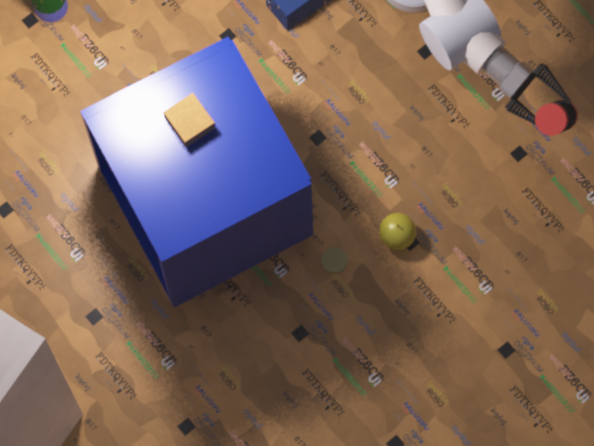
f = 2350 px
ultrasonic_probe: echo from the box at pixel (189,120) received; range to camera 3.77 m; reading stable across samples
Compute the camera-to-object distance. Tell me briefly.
From what you told me, 3.77 m.
